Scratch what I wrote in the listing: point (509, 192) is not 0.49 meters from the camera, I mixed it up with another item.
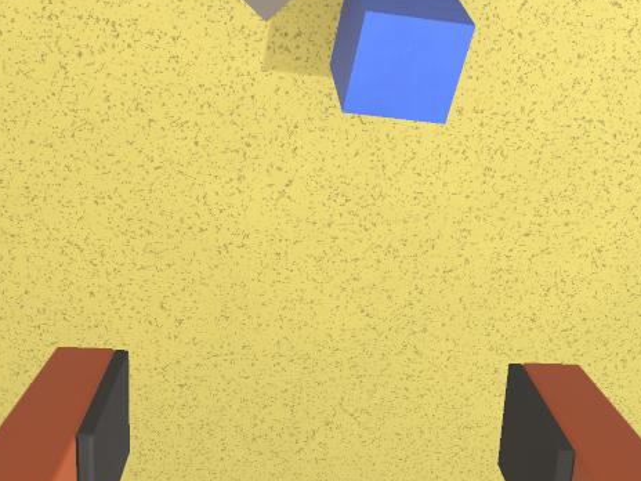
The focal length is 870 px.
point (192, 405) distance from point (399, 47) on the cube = 0.274 meters
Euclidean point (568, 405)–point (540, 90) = 0.314 meters
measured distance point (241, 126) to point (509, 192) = 0.145 meters
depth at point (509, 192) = 0.455 meters
